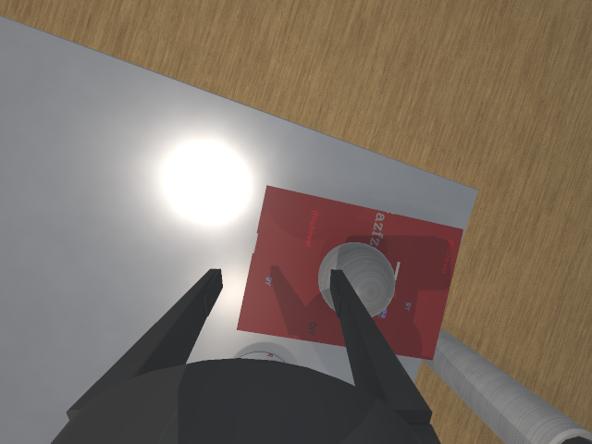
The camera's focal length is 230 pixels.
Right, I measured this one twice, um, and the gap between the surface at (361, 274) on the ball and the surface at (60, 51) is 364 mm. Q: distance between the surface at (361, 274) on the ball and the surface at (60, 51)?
364 mm

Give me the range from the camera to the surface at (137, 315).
251 mm

